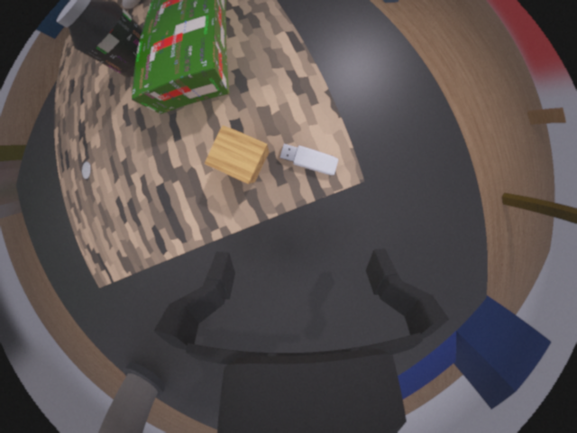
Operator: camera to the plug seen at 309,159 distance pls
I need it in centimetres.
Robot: 15.4 cm
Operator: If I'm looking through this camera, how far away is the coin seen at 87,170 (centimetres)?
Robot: 14.1 cm
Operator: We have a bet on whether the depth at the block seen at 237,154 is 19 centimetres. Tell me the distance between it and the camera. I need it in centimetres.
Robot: 11.8 cm
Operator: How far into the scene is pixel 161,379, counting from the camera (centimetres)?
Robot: 21.8 cm
